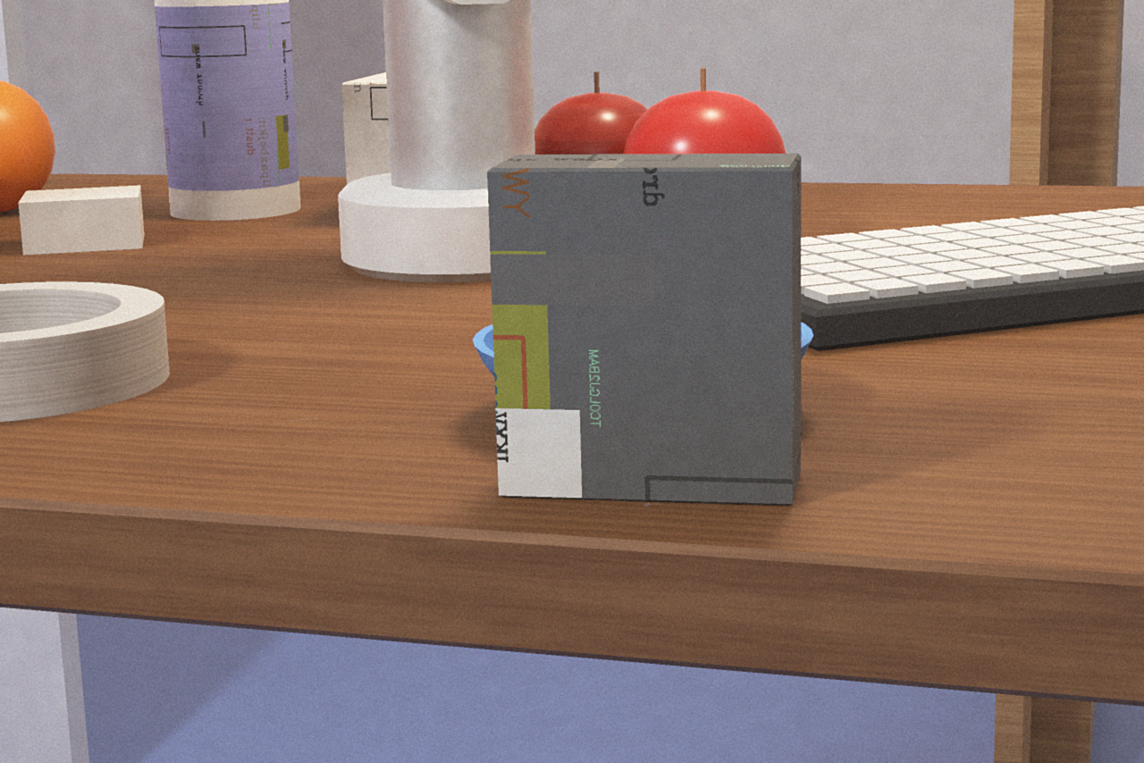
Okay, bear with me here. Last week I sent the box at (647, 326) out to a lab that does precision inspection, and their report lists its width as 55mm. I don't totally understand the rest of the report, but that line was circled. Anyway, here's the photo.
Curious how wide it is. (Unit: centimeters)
5.5 cm

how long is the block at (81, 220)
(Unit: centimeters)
4 cm

